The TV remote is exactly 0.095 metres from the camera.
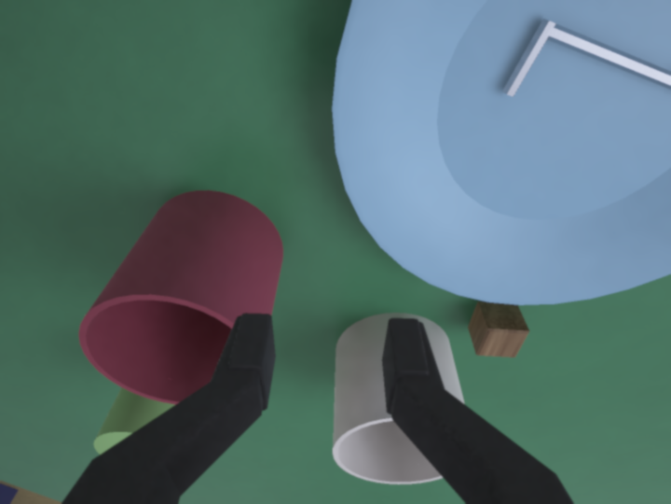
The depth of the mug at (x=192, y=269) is 0.172 metres.
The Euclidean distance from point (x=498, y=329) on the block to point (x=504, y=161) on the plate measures 0.107 metres.
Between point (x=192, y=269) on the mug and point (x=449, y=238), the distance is 0.136 metres.
